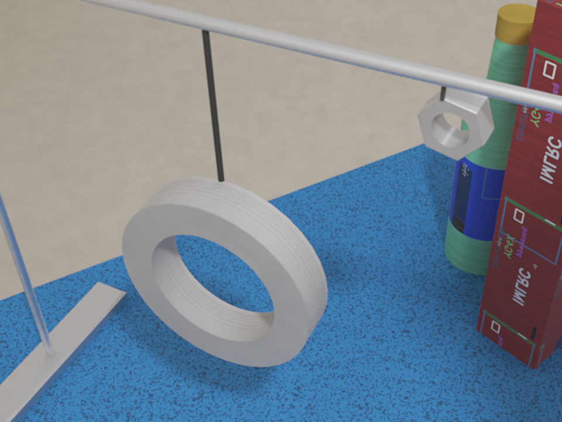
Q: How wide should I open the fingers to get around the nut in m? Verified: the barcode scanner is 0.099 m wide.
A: 0.028 m
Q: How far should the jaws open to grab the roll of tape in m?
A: 0.11 m
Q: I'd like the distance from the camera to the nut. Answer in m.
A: 0.337 m
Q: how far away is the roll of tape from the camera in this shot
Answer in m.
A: 0.393 m
